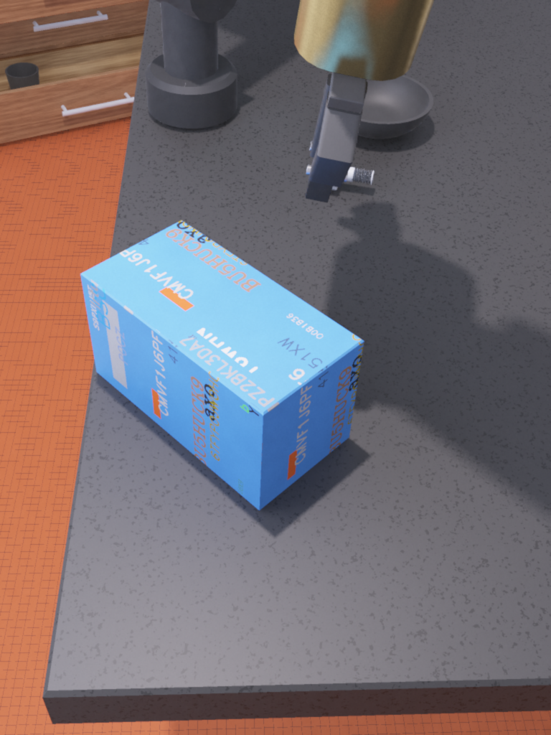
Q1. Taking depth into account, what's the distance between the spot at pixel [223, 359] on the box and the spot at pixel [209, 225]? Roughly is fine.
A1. About 20 centimetres.

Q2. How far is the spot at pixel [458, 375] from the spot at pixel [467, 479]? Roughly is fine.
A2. It's about 7 centimetres.

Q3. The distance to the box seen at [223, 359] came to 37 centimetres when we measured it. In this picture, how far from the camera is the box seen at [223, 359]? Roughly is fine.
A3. That's 37 centimetres.

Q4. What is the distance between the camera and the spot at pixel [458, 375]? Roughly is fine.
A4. 47 centimetres from the camera.

